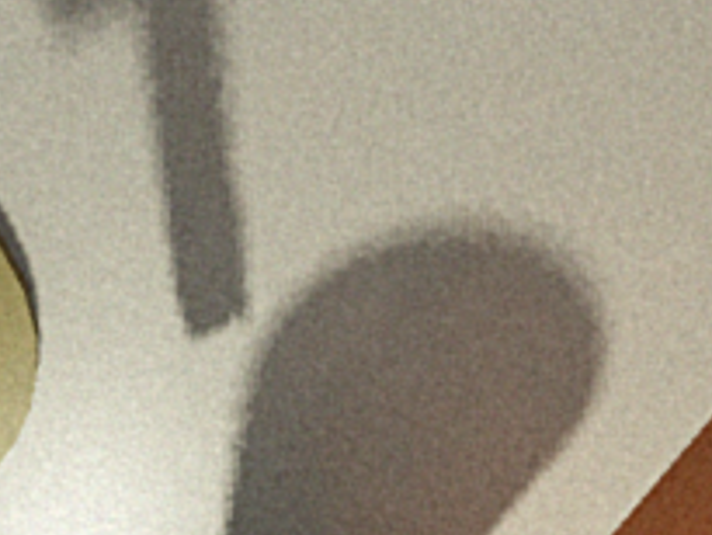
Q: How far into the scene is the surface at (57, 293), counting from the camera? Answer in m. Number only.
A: 0.152
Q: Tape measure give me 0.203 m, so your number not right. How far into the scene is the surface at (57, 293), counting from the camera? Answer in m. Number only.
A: 0.203
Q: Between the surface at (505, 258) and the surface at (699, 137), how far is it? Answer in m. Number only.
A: 0.064
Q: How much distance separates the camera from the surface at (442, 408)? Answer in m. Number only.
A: 0.246
